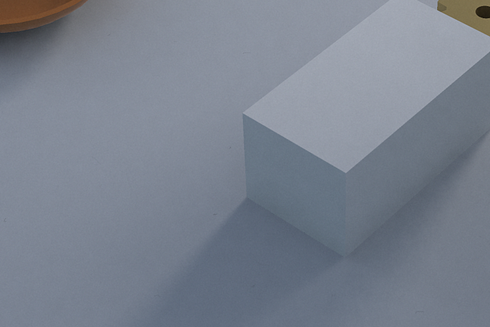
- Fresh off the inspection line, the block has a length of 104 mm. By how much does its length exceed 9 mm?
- That comes to 95 mm.
